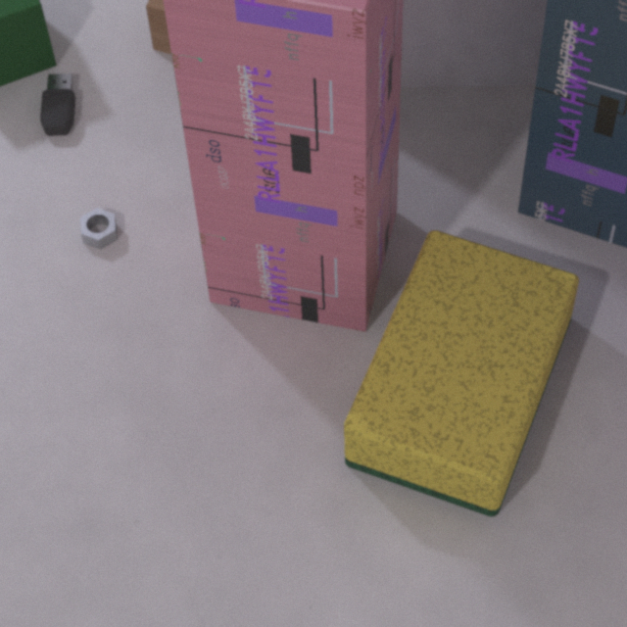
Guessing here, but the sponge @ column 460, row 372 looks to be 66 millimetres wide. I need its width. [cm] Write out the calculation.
Depth ≈ 69.2 cm
Endpoints: (381, 340), (541, 400)
Apparent span = √((541 - 381)² + (400 - 340)²) = 171 px
Focal length ≈ 1630 px
Physical span = depth · apparent span / focal length = 69.2 · 171 / 1630 = 7.3 cm
